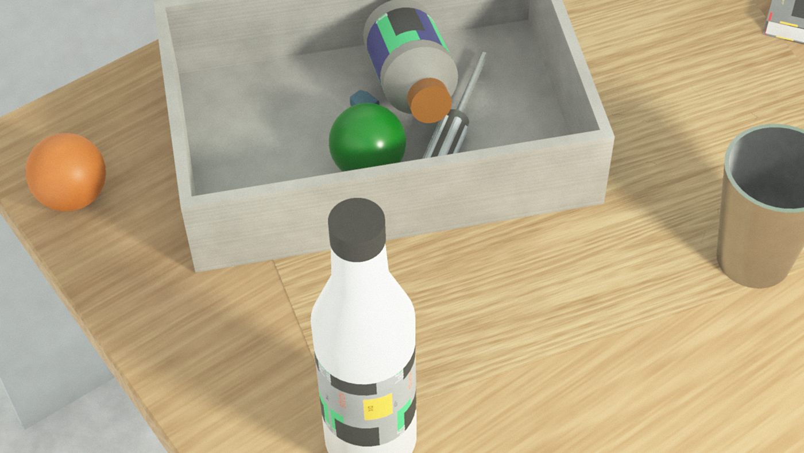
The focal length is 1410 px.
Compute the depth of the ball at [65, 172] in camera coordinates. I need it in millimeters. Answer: 997mm.
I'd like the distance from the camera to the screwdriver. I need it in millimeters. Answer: The camera is 1052mm from the screwdriver.
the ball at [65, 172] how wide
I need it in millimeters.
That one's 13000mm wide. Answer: Roughly 55mm. The 13000mm figure must have the wrong number or unit.
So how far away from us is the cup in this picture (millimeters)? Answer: Estimated at 925mm.
